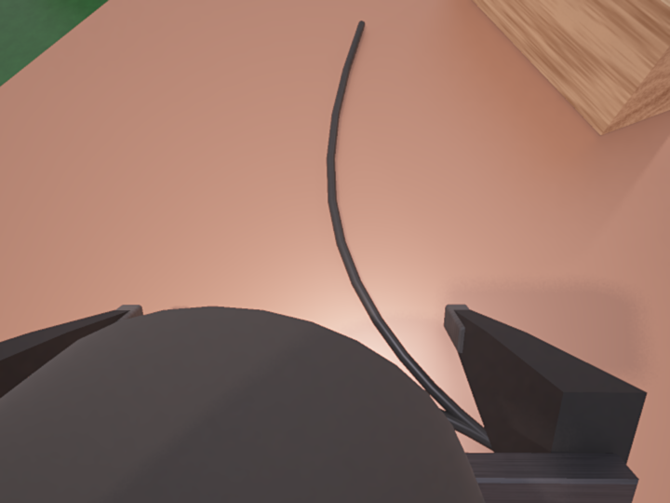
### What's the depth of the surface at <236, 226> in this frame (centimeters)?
16 cm

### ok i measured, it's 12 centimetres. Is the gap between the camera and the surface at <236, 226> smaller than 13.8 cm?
Yep

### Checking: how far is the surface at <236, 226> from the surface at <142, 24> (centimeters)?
12.9 cm

